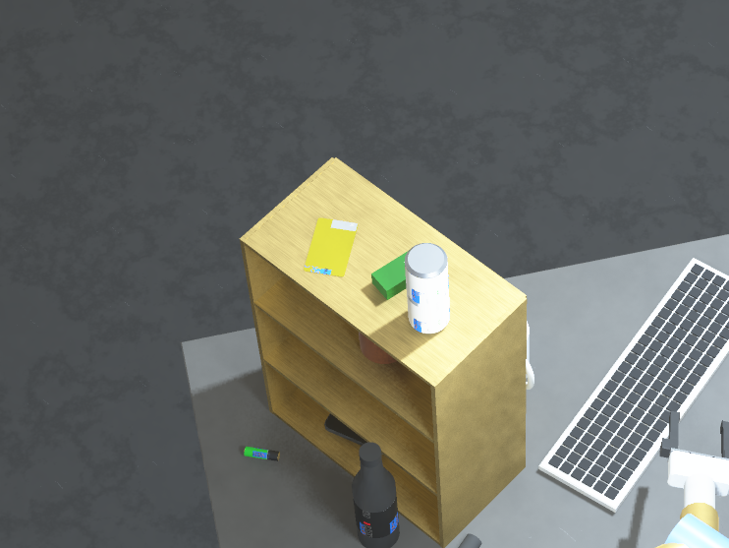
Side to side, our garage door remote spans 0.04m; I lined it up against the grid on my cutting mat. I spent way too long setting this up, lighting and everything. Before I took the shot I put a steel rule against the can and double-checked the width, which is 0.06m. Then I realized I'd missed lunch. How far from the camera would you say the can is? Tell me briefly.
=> Depth: 3.33m.
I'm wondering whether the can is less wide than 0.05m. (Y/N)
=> N
